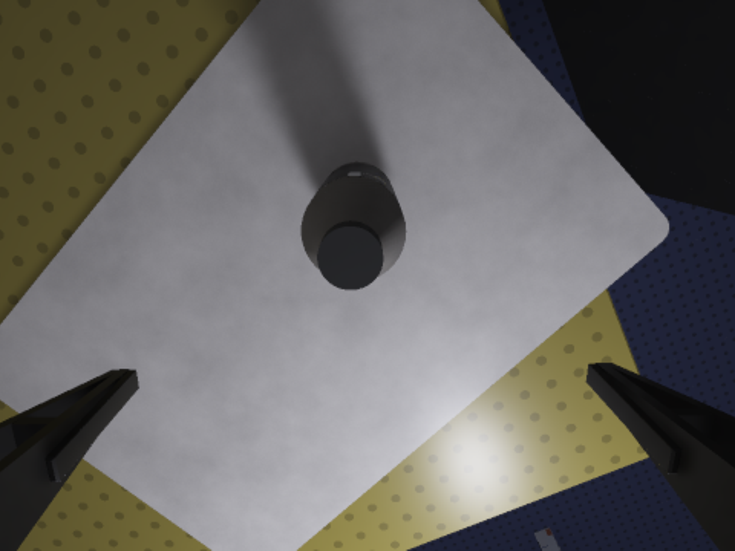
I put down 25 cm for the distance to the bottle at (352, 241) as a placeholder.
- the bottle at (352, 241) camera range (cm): 22
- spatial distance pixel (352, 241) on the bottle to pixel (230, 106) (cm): 22
